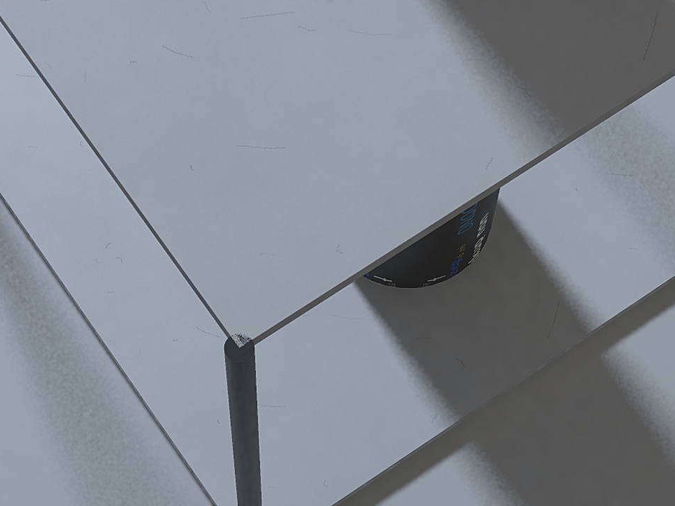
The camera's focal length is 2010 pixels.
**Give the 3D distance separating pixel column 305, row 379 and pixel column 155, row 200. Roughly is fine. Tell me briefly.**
They're about 25 centimetres apart.

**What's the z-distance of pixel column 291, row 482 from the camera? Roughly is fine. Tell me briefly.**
Looks like 82 centimetres.

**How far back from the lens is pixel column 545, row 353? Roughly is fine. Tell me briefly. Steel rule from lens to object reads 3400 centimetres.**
It looks closer to 85 centimetres, so I'd double-check that 3400 centimetres.

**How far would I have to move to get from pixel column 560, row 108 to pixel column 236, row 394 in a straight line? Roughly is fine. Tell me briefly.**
They're about 13 centimetres apart.

